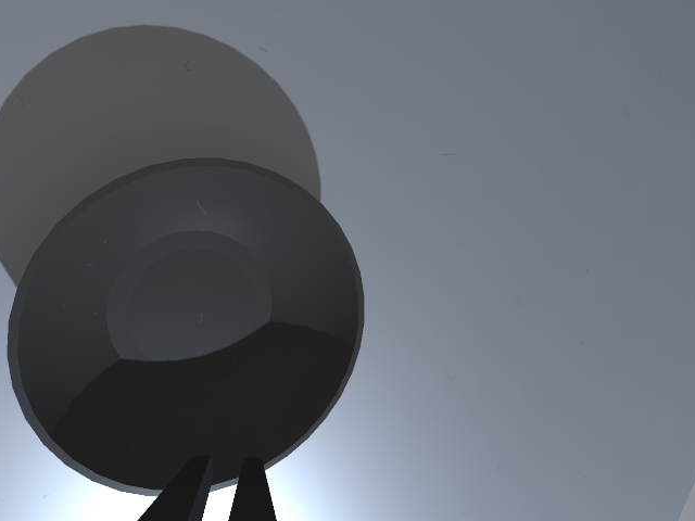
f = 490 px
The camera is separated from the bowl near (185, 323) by 0.22 metres.
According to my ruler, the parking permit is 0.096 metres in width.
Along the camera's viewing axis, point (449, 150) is 0.276 metres out.
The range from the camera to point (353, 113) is 0.244 metres.
